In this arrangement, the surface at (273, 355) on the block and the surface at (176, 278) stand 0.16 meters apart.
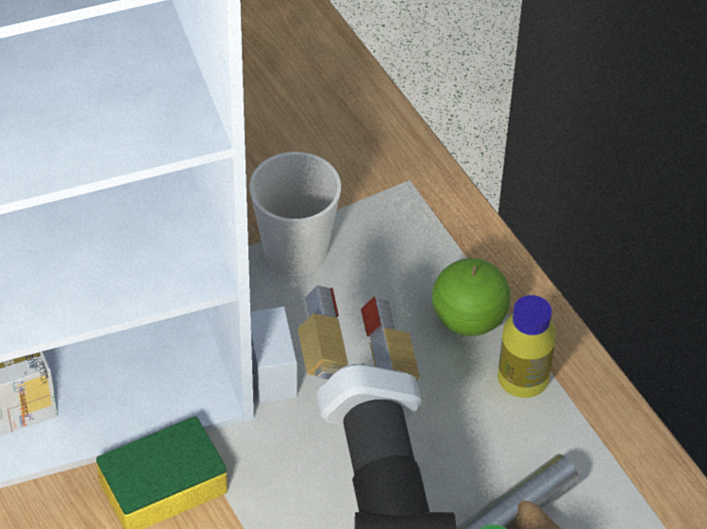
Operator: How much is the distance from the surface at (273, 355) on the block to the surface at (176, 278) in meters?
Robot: 0.16 meters.
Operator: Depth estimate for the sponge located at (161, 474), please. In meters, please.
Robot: 1.85 meters.
